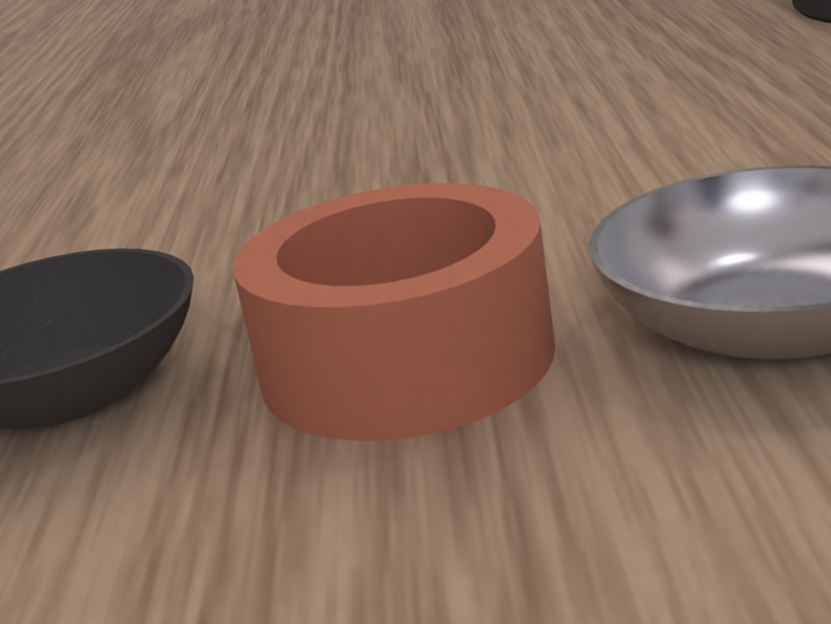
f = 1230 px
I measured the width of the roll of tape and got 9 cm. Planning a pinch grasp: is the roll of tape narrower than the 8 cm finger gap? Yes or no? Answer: no
